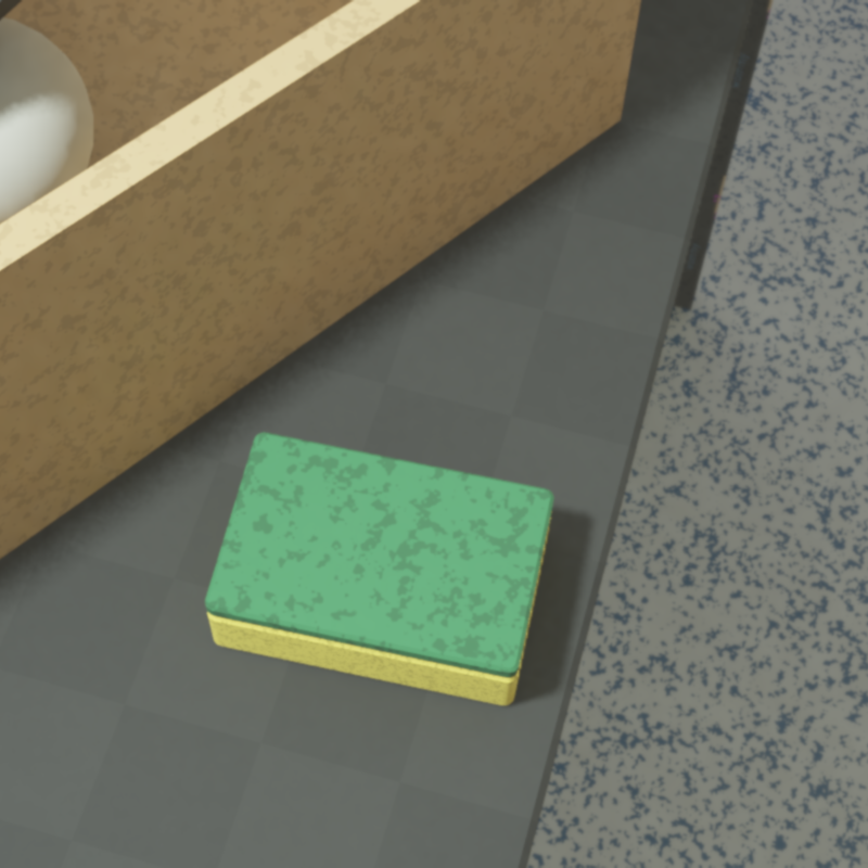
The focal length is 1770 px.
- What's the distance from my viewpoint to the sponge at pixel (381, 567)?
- Approximately 47.9 cm
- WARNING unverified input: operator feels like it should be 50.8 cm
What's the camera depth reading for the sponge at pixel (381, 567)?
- Approximately 47.9 cm
